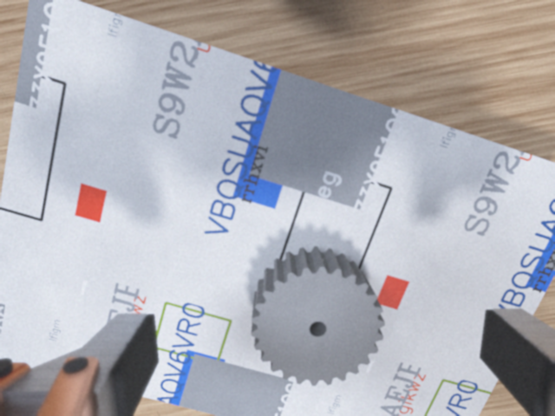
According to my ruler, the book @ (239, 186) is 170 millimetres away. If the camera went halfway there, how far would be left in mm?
85 millimetres.
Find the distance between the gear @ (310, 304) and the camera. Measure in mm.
About 158 millimetres.
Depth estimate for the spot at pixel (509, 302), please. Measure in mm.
About 186 millimetres.
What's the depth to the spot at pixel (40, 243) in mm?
About 176 millimetres.
